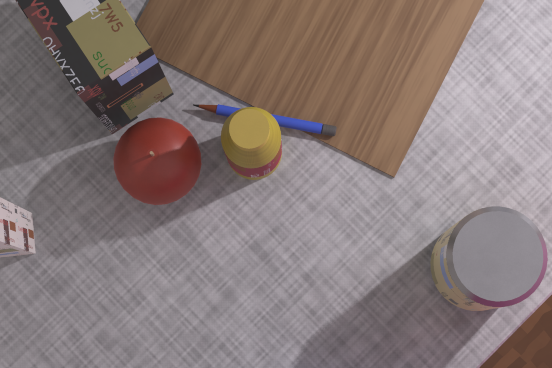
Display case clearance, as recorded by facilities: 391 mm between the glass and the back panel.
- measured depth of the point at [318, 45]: 993 mm
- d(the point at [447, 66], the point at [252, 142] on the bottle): 209 mm
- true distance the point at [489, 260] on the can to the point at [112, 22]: 320 mm
